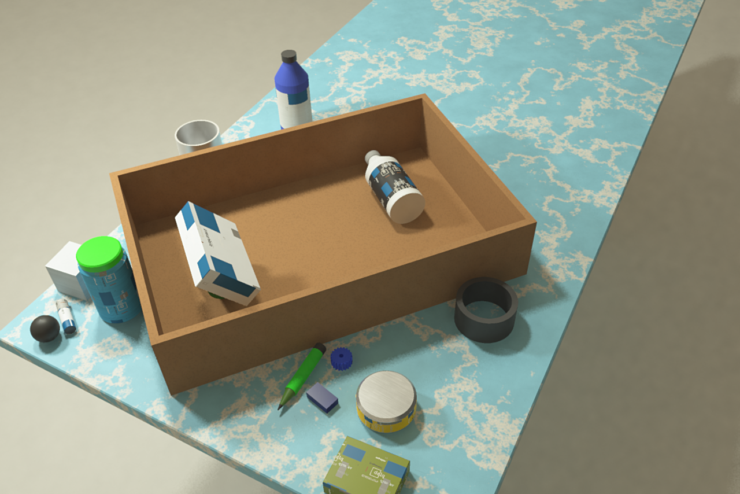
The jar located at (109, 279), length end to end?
14.2 cm.

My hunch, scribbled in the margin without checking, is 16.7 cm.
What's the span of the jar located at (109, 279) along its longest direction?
14.2 cm.

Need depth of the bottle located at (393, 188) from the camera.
124.3 cm.

